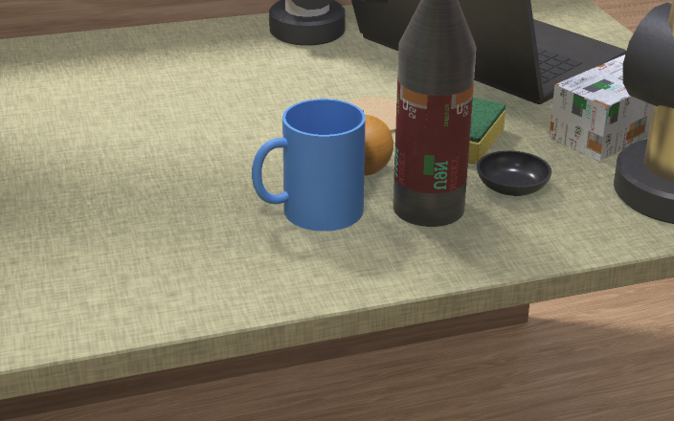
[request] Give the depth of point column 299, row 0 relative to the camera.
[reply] 155.4 cm
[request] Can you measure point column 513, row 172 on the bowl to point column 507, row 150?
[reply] 2.6 cm
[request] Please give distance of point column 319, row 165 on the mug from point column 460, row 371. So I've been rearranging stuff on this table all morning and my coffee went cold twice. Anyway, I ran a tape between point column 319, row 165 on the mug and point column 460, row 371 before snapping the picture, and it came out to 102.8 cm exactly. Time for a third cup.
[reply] 102.8 cm
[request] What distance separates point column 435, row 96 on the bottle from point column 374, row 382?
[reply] 103.4 cm
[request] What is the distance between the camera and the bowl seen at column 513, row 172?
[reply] 129.5 cm
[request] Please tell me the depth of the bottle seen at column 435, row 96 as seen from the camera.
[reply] 112.6 cm
